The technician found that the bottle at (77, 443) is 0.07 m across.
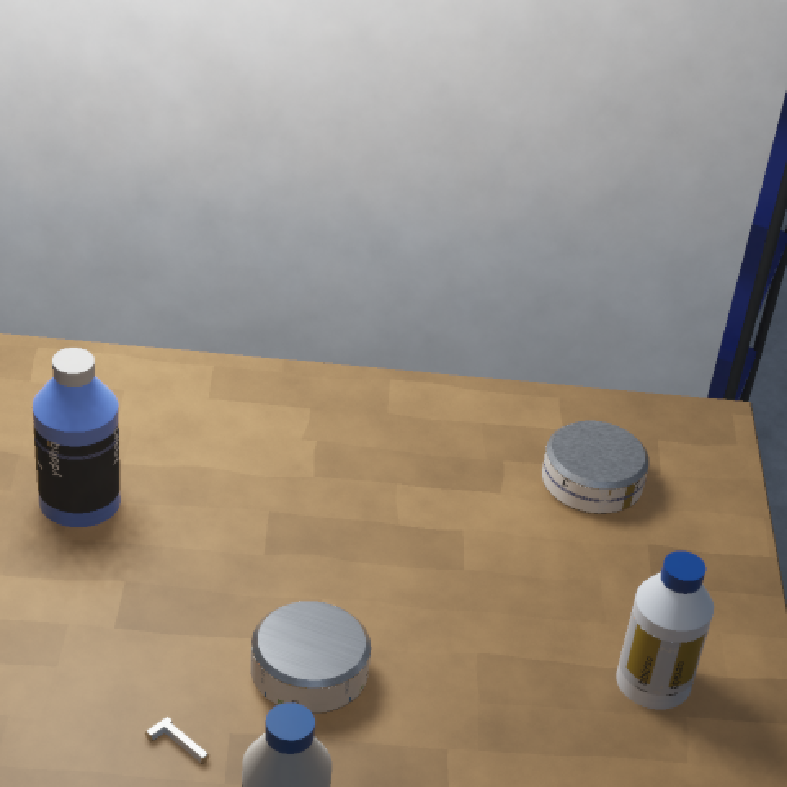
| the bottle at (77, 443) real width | 0.07 m |
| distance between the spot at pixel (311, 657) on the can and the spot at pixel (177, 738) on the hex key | 0.13 m |
